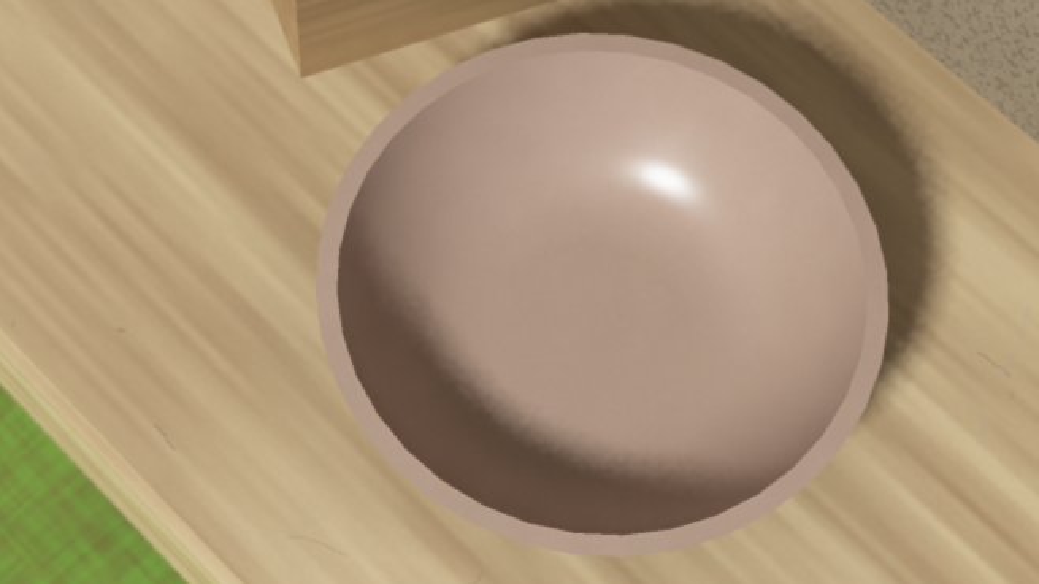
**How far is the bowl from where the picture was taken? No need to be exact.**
Roughly 13 in from the viewpoint.

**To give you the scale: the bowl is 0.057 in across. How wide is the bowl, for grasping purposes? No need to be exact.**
I think there's been a mix-up: it looks like 3 in, not 0.057 in.

